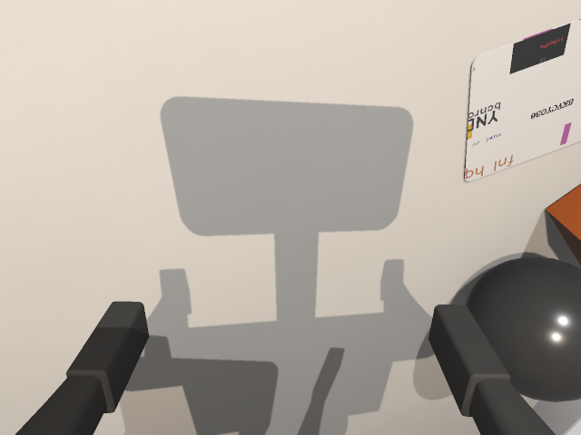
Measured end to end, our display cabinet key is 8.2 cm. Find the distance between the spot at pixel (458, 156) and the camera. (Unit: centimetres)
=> Close to 16 cm.
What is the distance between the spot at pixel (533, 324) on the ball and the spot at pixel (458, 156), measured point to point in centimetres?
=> I'd say 7.8 cm.
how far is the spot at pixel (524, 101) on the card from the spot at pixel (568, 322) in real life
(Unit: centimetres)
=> ~9.1 cm
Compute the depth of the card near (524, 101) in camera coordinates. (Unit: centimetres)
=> Roughly 14.9 cm from the viewpoint.
